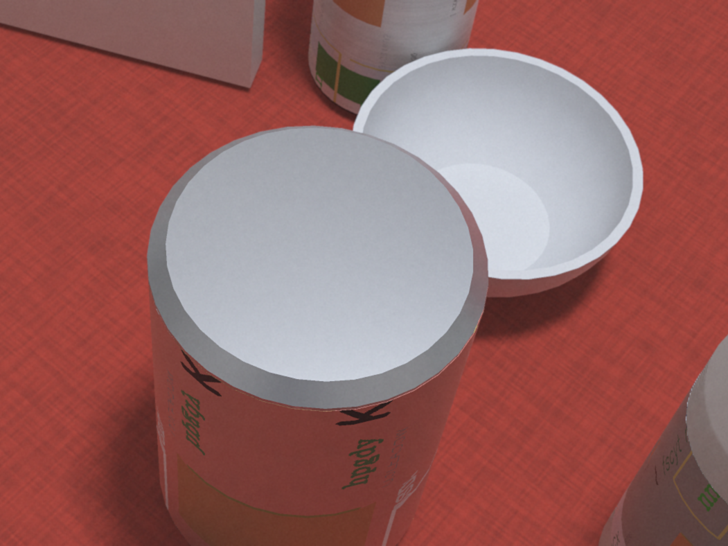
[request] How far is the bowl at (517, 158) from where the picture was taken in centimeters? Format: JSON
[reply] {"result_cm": 43.6}
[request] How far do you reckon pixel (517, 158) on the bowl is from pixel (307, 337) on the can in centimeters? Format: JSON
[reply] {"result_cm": 18.5}
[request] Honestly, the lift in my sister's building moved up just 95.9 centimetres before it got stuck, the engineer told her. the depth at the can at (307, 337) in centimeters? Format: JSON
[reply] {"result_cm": 26.9}
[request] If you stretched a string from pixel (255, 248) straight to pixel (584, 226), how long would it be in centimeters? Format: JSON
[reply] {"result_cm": 16.4}
